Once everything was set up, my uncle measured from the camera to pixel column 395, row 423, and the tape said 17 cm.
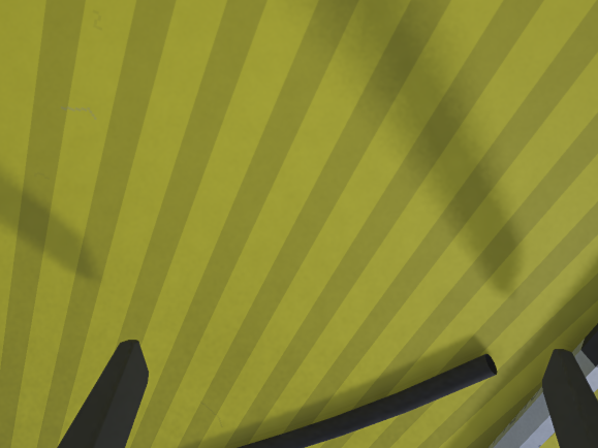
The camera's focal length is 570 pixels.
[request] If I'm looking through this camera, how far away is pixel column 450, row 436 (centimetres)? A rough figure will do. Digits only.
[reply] 17
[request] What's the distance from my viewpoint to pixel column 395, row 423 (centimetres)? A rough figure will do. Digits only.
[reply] 17
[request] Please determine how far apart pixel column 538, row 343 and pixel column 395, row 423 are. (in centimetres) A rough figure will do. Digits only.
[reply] 5
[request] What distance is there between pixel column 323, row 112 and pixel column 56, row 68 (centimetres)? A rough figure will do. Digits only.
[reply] 5
